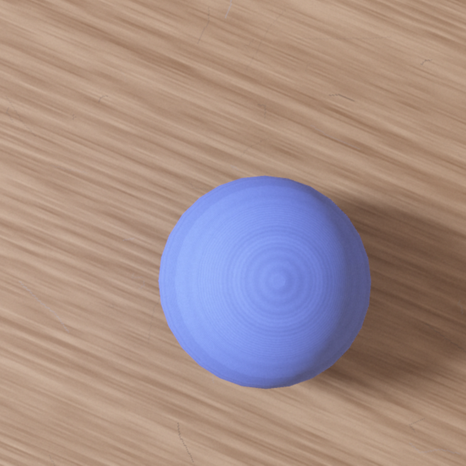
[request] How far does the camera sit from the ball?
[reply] 21 cm
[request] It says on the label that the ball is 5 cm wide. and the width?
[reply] 5 cm
